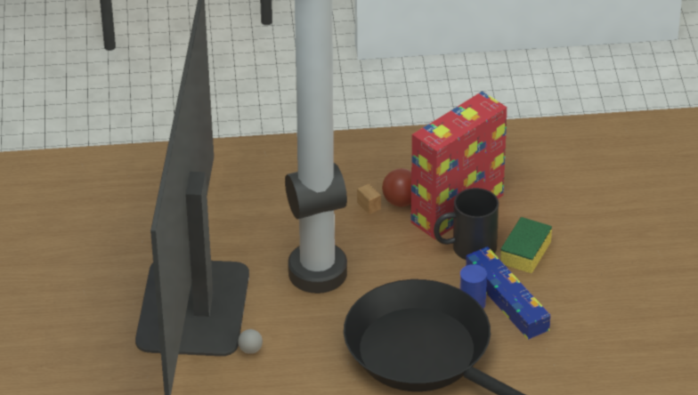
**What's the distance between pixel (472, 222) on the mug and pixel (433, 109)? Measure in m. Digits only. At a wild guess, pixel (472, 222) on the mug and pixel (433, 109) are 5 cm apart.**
1.55

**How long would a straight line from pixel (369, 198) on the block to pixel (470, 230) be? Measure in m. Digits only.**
0.21

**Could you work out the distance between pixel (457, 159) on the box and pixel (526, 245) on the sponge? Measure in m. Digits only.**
0.19

